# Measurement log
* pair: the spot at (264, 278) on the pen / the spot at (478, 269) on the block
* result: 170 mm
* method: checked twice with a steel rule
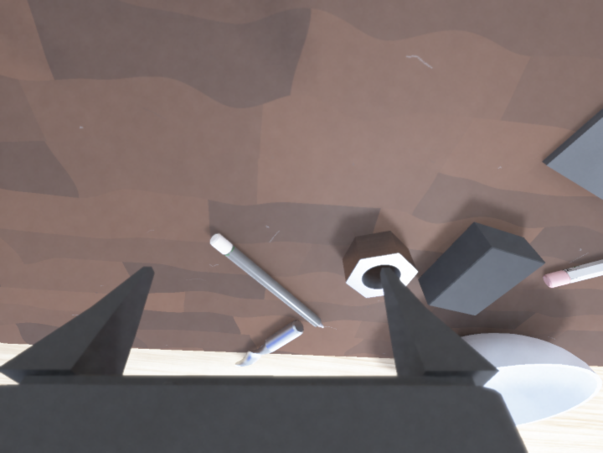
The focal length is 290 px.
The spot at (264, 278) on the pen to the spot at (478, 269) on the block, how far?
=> 170 mm.
